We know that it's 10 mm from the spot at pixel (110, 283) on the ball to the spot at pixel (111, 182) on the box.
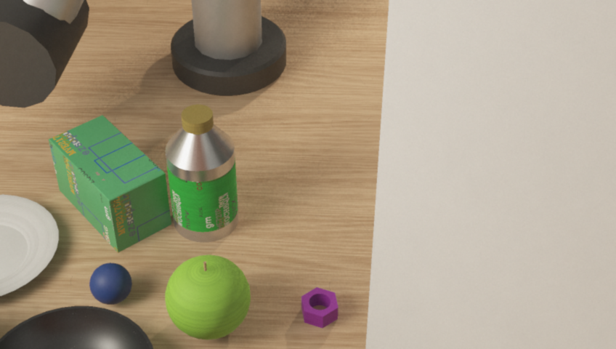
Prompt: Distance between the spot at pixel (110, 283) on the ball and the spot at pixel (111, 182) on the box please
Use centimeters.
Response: About 10.5cm, going by the photo. Is 10 mm a typo?

